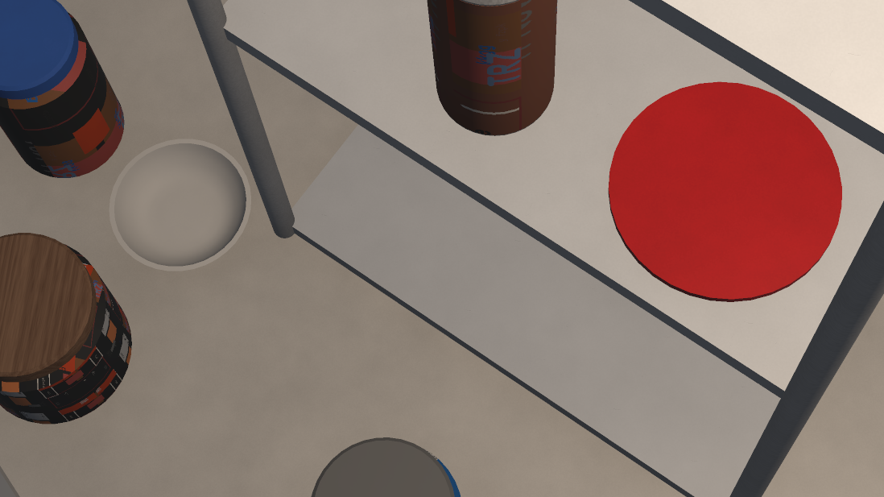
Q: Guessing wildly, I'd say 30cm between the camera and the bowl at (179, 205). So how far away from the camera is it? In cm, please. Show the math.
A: Actual size: about 8.3 cm
Endpoints: (130, 255), (229, 155)
Size in pixels = sqrt((229 - 130)^2 + (255 - 155)^2) = 141 px
Focal length: about 1780 px
Distance from the camera = focal length * actual size / size in pixels = 1780 * 8.3 / 141 = 104.8 cm
